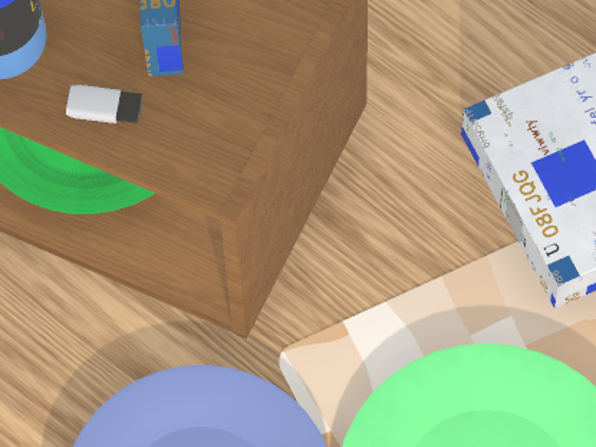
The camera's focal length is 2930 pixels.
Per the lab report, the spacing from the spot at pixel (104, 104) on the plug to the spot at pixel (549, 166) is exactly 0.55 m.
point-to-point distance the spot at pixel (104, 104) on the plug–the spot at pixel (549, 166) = 0.55 m
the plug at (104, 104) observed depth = 3.02 m
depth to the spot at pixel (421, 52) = 3.42 m
